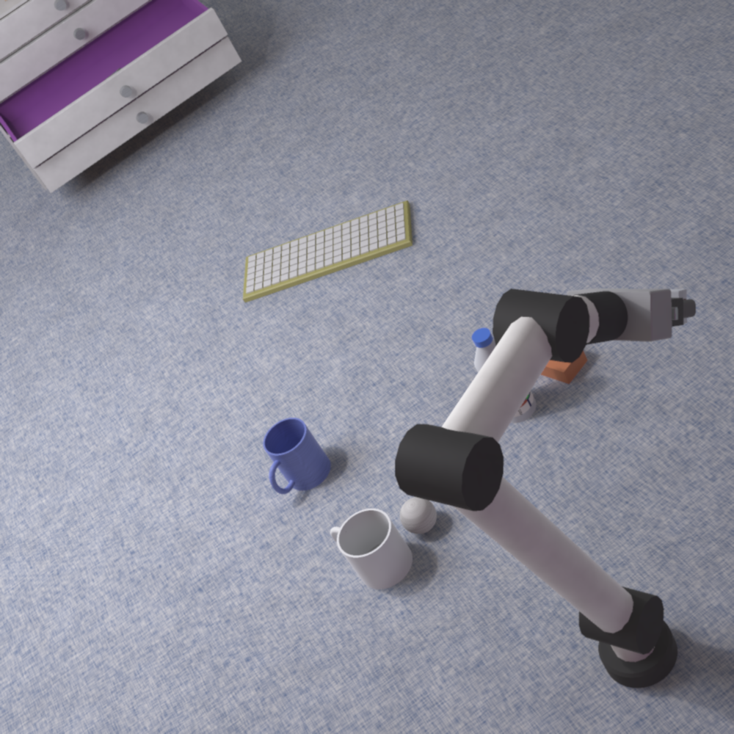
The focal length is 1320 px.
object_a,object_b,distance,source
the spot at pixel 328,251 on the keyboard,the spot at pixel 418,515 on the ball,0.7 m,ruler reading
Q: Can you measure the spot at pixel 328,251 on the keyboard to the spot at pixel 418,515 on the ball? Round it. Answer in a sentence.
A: Going straight from the spot at pixel 328,251 on the keyboard to the spot at pixel 418,515 on the ball covers 0.7 m.
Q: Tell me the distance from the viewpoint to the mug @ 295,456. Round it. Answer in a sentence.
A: The depth at the mug @ 295,456 is 2 m.
